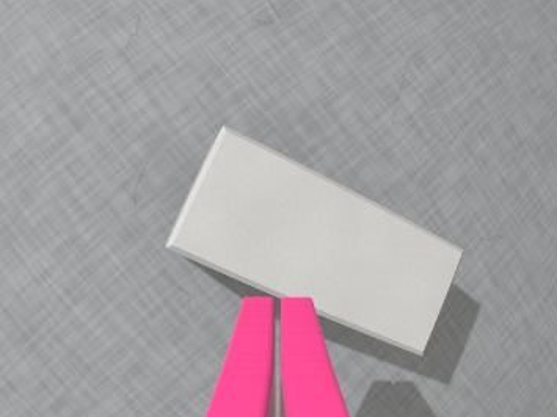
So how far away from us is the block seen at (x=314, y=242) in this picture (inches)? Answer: 4.3 inches.
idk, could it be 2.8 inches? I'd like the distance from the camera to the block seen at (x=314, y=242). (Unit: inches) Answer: 4.3 inches.
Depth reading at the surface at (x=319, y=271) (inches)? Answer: 4.3 inches.
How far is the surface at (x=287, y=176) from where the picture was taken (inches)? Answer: 4.2 inches.
